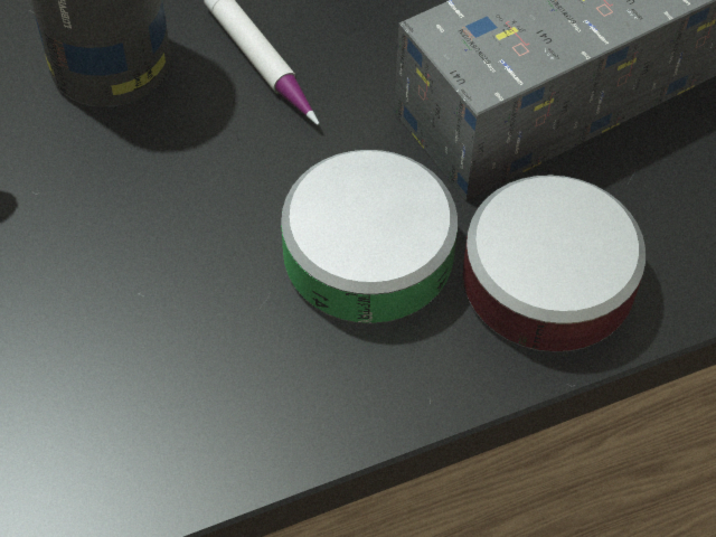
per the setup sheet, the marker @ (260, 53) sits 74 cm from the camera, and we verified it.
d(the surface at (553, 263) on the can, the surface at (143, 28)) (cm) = 24
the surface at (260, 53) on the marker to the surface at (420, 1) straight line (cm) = 10.3
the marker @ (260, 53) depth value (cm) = 74
